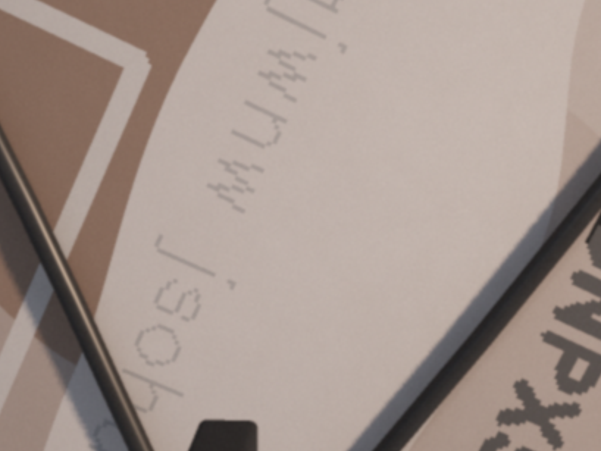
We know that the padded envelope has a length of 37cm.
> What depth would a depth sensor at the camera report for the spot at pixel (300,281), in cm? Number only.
14.7
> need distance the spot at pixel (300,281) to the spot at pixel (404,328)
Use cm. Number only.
2
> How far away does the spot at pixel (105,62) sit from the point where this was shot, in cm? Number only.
14.1
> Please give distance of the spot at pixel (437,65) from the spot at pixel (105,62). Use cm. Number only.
5.4
